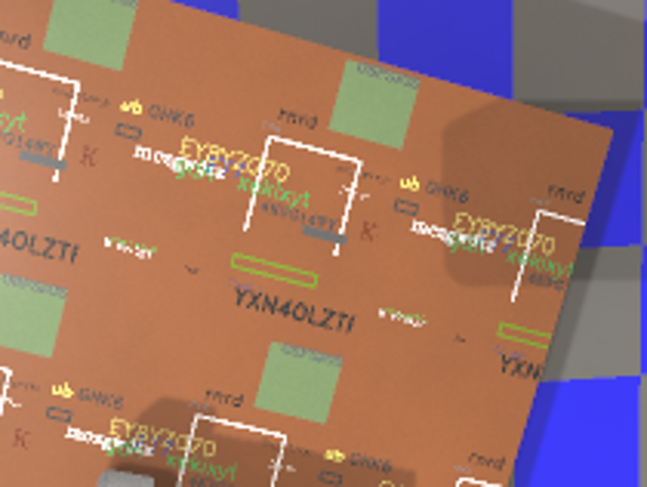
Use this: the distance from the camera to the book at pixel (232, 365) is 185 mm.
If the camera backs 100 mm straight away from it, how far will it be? 285 mm
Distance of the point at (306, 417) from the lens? 188 mm
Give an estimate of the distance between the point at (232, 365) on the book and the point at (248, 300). 11 mm
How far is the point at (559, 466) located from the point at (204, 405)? 77 mm
